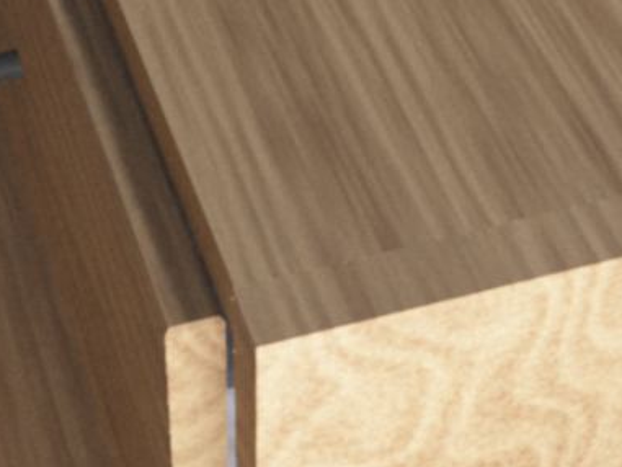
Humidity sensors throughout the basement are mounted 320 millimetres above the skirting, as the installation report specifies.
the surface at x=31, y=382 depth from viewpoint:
719 millimetres
